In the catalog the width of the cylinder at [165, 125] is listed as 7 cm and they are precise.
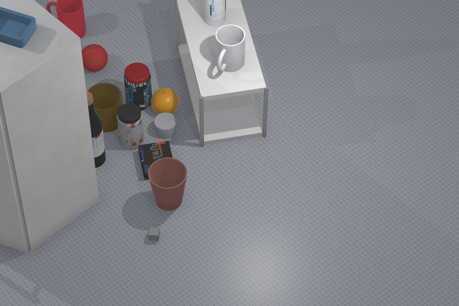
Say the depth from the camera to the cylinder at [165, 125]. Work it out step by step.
True size ≈ 7.0 cm (as stated)
Opposite edges: (154, 125), (176, 125)
Size in pixels = 176 − 154 = 22 px
Focal length ≈ 1330 px
Depth = focal length × true size / size in pixels = 1330 × 7.0 / 22 = 423.2 cm
